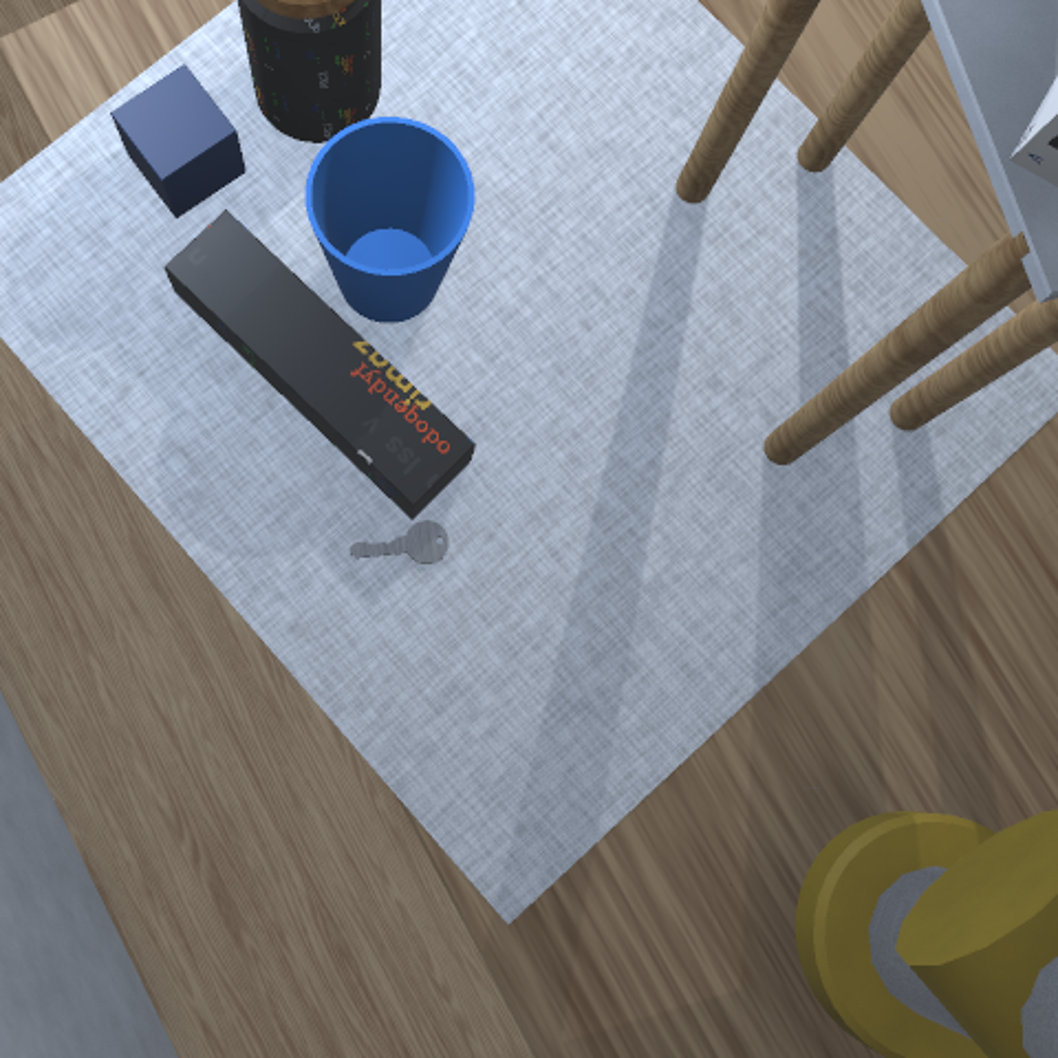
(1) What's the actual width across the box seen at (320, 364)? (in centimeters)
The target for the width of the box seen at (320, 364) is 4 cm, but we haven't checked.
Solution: 5
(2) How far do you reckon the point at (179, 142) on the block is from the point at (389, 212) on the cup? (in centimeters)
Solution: 11.6
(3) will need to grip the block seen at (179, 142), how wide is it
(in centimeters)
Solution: 5.2
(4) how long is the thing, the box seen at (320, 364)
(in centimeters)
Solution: 18.5
